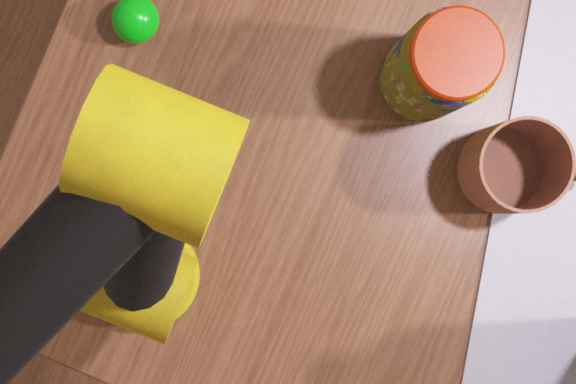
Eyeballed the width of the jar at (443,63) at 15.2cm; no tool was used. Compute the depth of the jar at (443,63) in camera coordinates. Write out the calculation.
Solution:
True size ≈ 7.9 cm
Endpoints: (408, 30), (477, 99)
Size in pixels = √((477 - 408)² + (99 - 30)²) = 98 px
Focal length ≈ 1010 px
Depth = focal length × true size / size in pixels = 1010 × 7.9 / 98 = 81.4 cm
